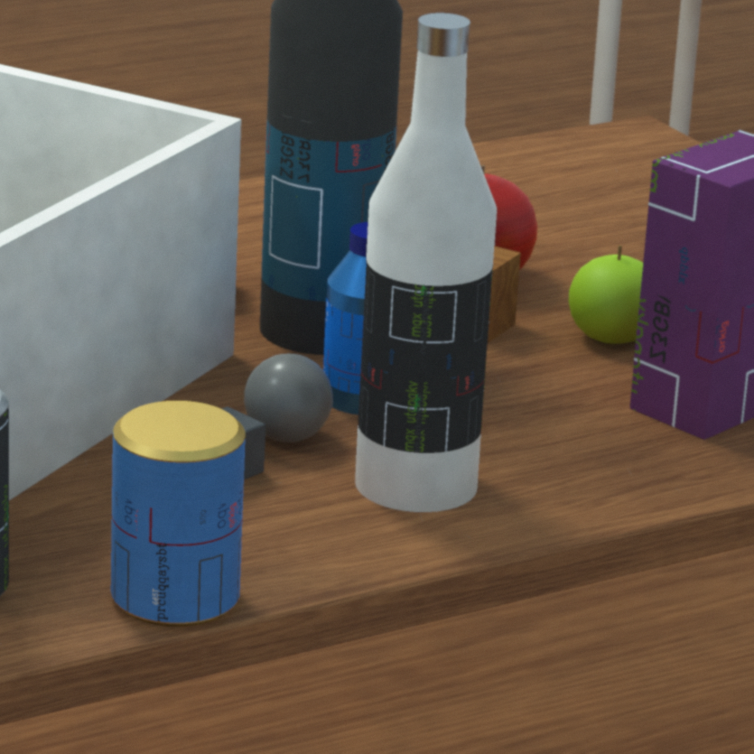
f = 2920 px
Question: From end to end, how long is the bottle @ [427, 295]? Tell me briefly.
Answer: Approximately 0.31 metres.

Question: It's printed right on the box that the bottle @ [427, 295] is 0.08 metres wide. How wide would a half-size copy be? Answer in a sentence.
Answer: It works out to 0.04 metres.

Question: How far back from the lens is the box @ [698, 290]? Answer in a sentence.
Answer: It's 1.98 metres away.

